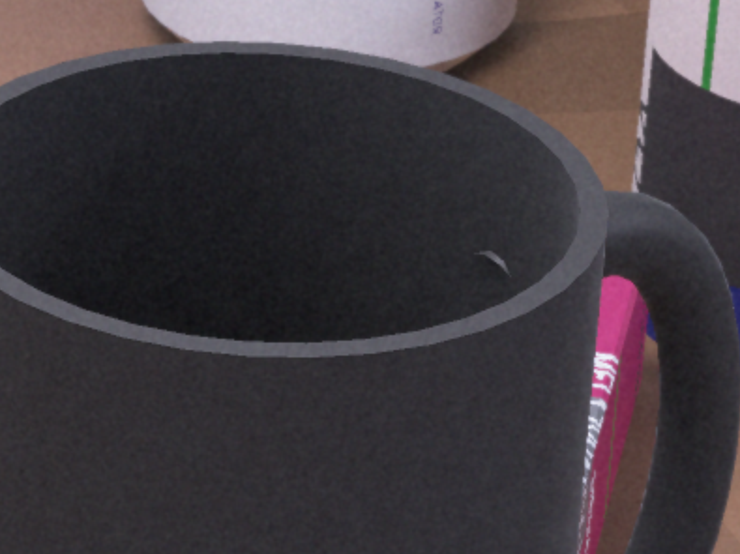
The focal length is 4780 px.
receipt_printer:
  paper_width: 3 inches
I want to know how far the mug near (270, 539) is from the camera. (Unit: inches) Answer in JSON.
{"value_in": 19}

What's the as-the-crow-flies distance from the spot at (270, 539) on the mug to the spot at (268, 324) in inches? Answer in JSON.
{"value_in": 3}

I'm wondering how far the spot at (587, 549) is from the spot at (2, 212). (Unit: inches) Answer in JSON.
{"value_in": 6}

